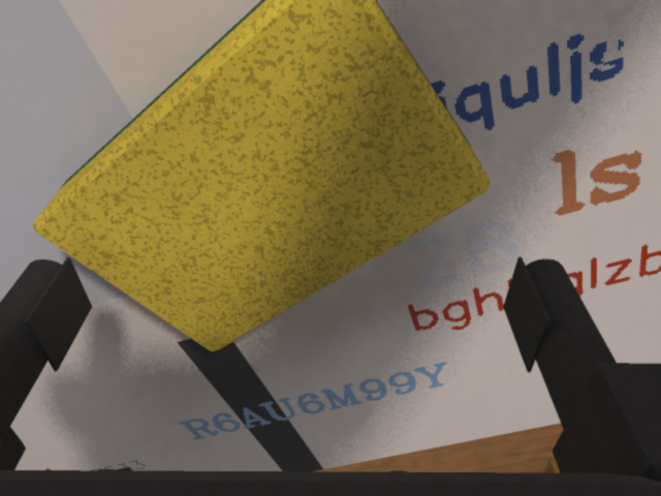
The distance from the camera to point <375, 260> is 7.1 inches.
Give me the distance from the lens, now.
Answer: 7.1 inches
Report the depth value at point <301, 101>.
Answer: 4.6 inches
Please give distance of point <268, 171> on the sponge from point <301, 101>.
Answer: 0.8 inches
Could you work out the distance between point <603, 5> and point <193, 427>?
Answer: 9.5 inches
